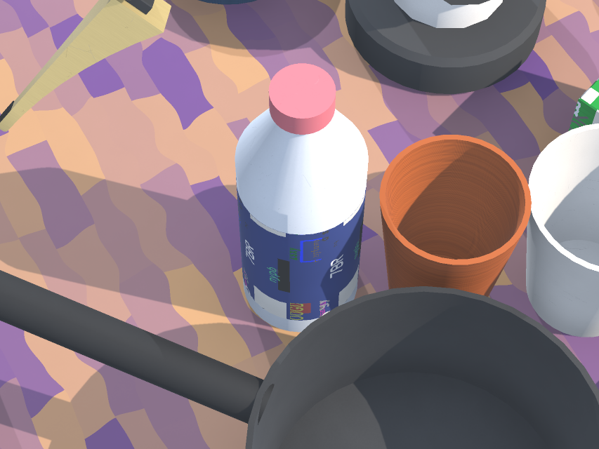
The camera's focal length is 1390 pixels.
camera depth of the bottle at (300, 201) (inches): 25.6
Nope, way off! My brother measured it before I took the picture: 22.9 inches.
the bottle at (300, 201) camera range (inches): 22.9
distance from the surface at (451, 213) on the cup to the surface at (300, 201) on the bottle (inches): 4.6
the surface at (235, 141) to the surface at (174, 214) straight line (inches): 2.1
